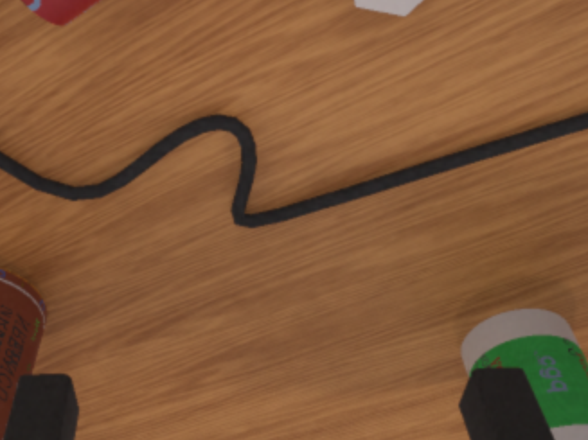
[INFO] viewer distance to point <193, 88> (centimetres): 22.2
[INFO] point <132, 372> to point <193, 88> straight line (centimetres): 16.2
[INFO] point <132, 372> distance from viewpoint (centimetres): 31.9
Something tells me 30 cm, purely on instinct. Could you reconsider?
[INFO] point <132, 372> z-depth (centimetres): 31.9
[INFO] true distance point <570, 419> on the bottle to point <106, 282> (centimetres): 19.2
